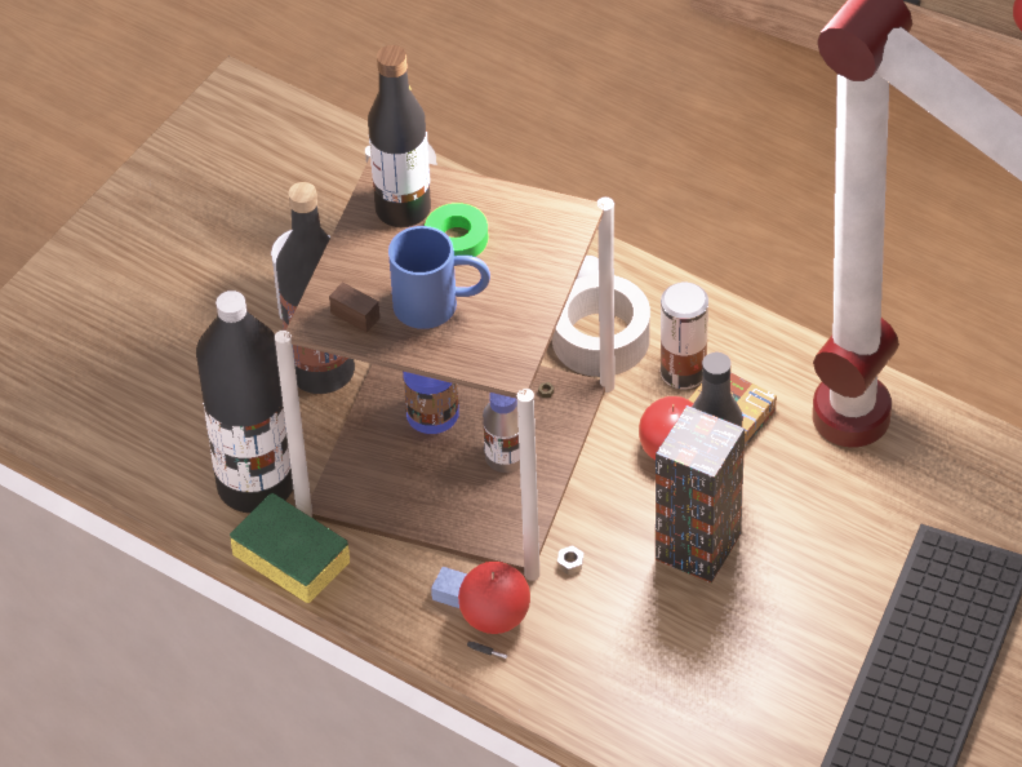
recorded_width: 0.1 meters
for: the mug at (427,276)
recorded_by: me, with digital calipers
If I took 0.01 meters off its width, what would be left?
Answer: 0.09 meters
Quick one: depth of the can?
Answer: Around 4 meters
